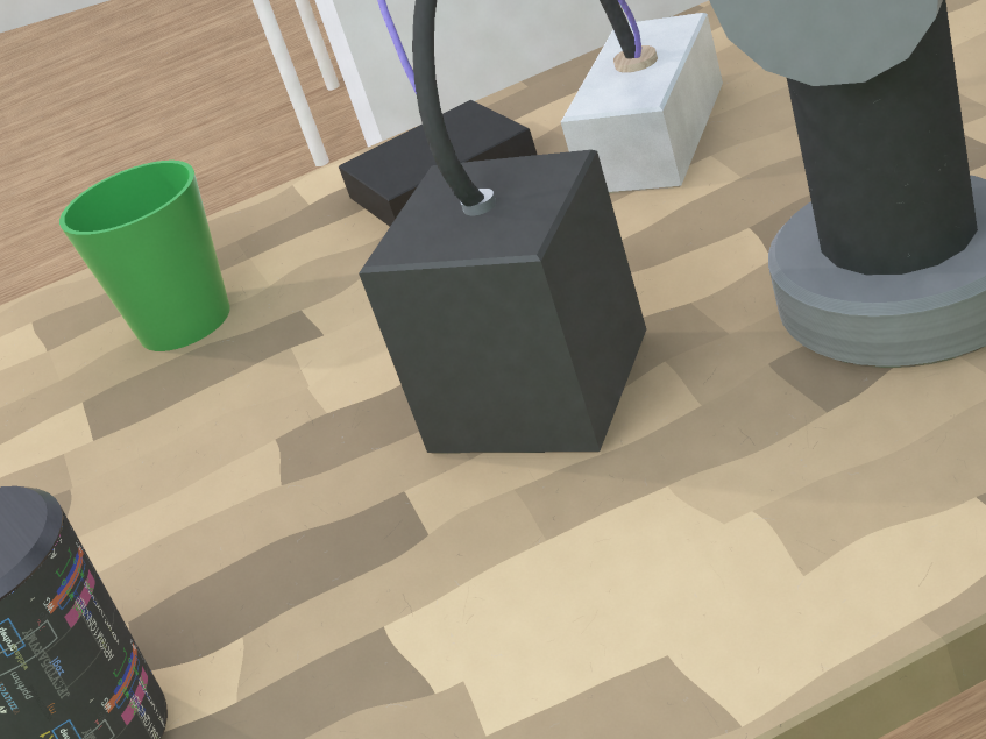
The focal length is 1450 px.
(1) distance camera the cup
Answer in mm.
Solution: 800 millimeters
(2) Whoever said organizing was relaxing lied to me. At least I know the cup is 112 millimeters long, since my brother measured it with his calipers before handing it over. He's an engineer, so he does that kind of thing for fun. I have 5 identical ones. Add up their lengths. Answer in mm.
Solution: 560 millimeters
